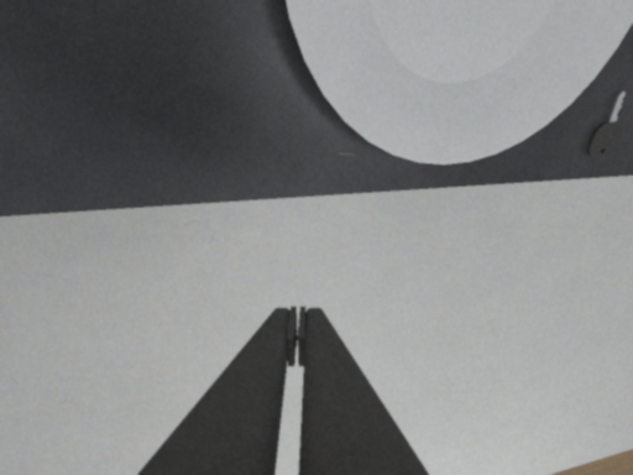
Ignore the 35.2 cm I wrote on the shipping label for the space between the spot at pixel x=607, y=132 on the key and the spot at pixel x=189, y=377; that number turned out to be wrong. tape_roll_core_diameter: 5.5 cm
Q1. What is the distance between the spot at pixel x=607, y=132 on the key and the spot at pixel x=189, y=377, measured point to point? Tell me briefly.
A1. They're about 38.3 cm apart.

